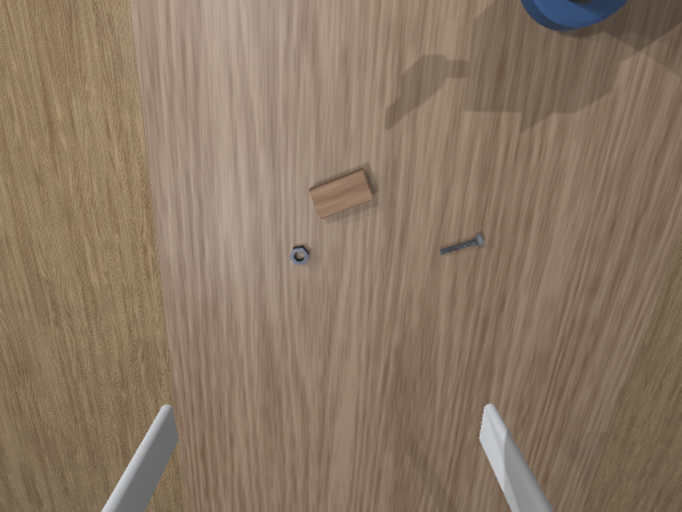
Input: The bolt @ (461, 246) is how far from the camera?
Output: 372 millimeters.
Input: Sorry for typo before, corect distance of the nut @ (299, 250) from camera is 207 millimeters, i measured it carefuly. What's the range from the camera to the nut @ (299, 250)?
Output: 207 millimeters.
